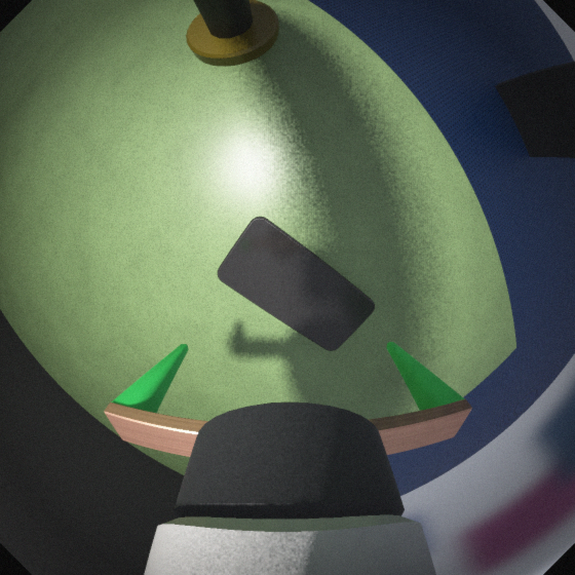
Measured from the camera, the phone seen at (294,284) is 0.228 metres away.
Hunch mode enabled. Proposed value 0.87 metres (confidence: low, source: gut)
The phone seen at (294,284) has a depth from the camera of 0.228 metres.
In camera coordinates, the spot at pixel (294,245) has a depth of 0.214 metres.
